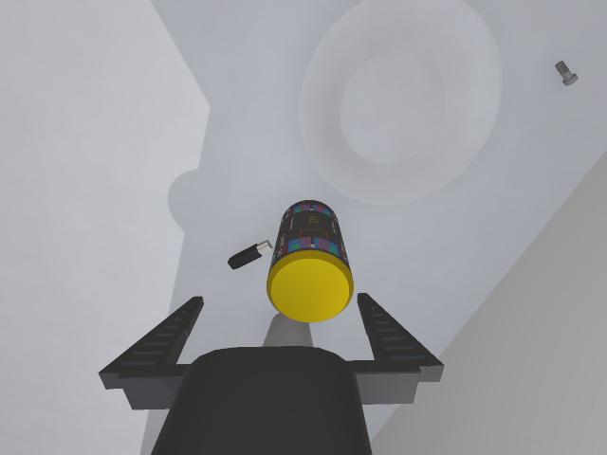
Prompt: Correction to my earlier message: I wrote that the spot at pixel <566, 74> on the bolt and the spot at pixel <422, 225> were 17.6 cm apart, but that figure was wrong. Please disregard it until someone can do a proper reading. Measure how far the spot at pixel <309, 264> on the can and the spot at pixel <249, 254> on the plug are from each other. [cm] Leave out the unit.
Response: 14

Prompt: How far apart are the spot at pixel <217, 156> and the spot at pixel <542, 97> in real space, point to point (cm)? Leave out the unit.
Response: 31.8

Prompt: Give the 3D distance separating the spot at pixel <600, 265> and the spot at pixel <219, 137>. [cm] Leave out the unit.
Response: 64

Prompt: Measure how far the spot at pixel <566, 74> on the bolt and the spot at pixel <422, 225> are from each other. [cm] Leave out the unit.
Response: 17.9

